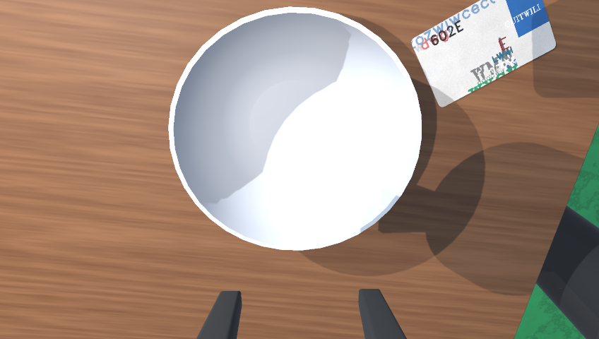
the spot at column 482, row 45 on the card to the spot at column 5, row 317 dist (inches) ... 17.5
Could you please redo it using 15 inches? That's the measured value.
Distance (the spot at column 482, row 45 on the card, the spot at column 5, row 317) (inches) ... 15
